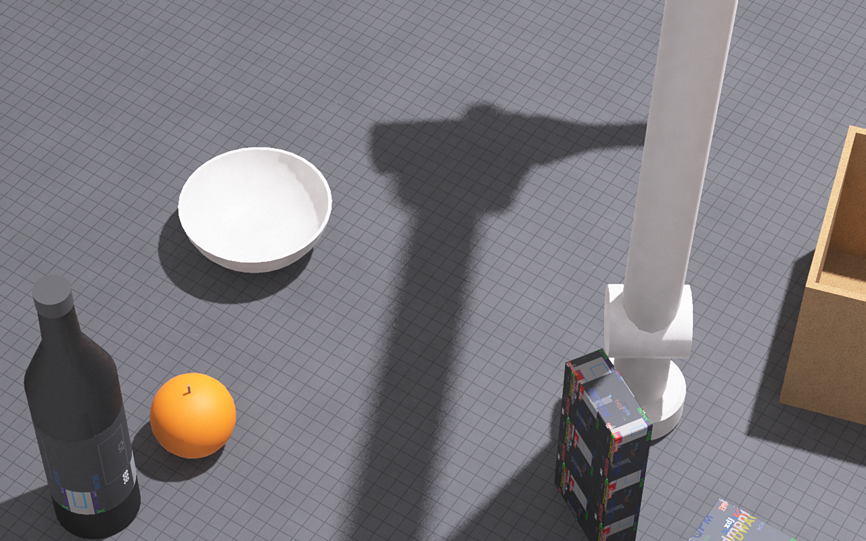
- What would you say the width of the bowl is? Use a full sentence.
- The span of the bowl from edge to edge is 0.15m.
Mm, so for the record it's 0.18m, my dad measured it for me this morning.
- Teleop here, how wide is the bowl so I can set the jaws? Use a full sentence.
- For the bowl, the width is 0.18m.
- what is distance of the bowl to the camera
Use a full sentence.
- Relative to the camera, the bowl sits at a depth of 2.54m.
